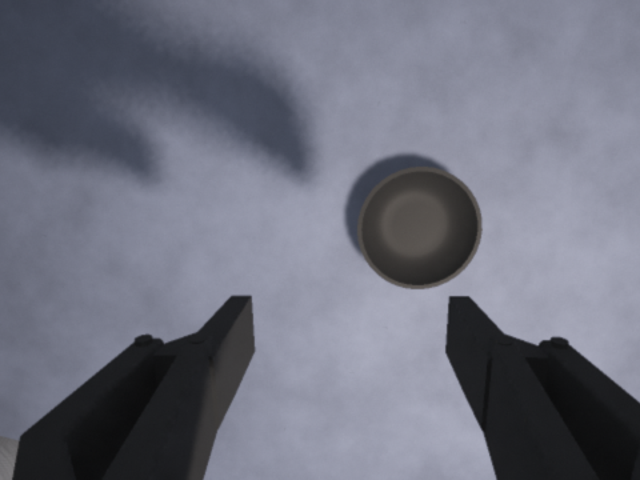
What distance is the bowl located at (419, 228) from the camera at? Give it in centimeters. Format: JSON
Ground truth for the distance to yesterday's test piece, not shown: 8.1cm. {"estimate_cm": 28.8}
